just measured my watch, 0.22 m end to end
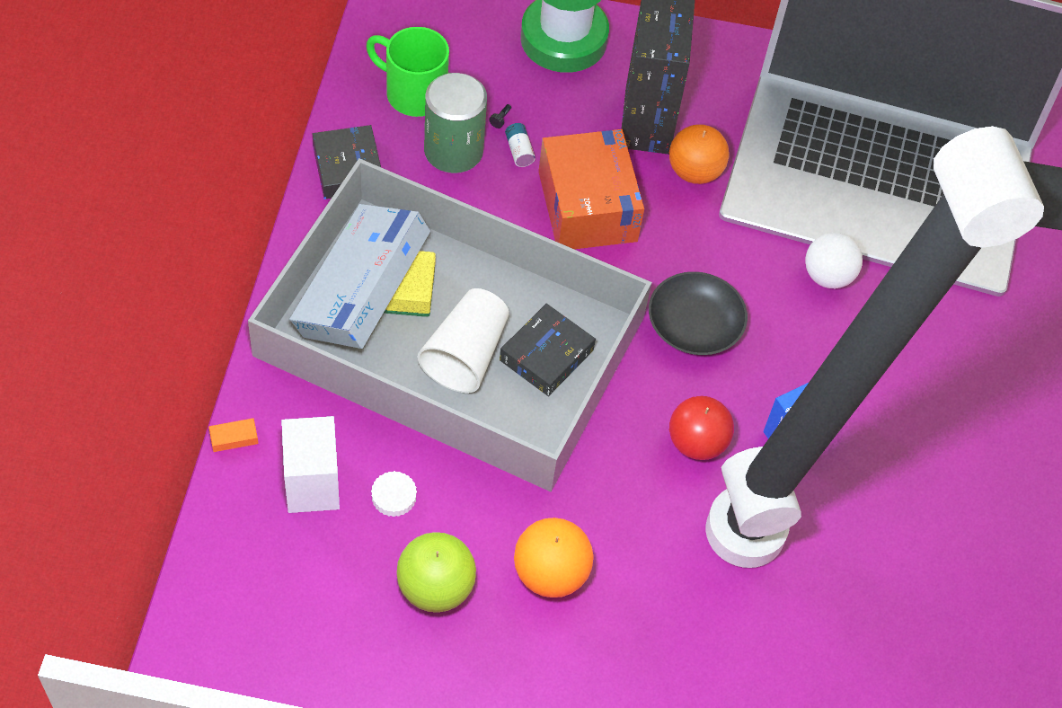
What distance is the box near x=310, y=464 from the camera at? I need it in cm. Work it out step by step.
True span ~ 10.5 cm
Edge pixels: (307, 417), (313, 511)
Apparent span = sqrt((313 - 307)**2 + (511 - 417)**2) = 94 px
Focal length ~ 1720 px
Depth = focal length * true span / apparent span = 1720 * 10.5 / 94 = 192.1 cm
